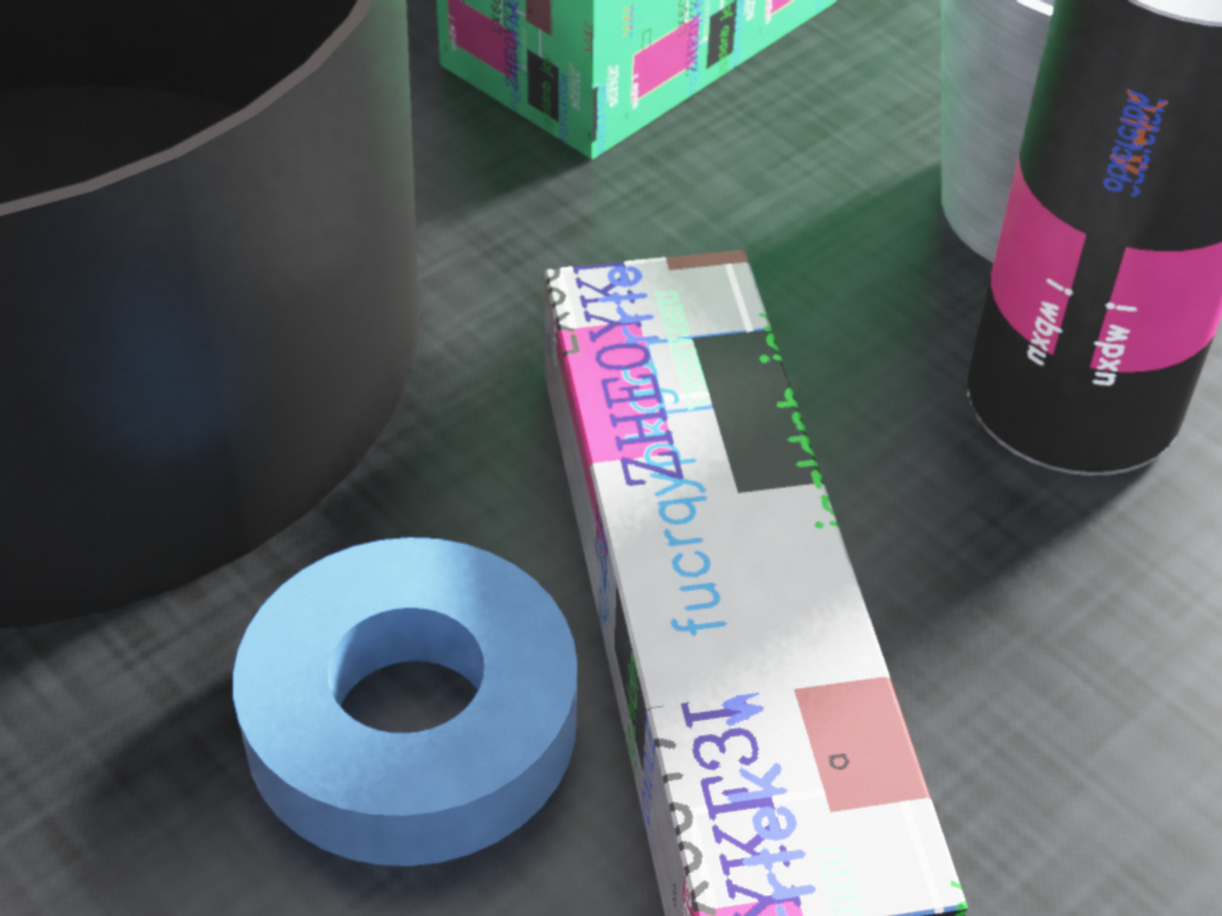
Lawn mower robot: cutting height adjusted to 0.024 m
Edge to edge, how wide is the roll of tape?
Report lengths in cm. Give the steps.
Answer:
Distance from the camera ≈ 38.2 cm
Opposite edges: (235, 701), (576, 701)
Size in the image = 576 - 235 = 341 px
Focal length ≈ 1890 px
Physical size = distance from the camera · size in the image / focal length = 38.2 · 341 / 1890 = 6.9 cm
